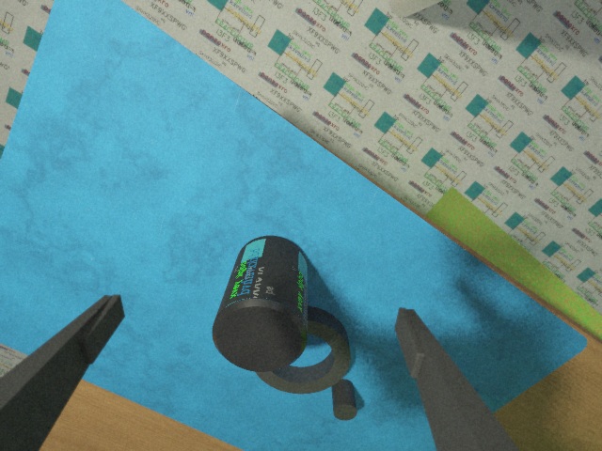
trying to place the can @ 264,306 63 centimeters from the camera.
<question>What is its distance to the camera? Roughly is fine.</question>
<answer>Approximately 25 centimeters.</answer>
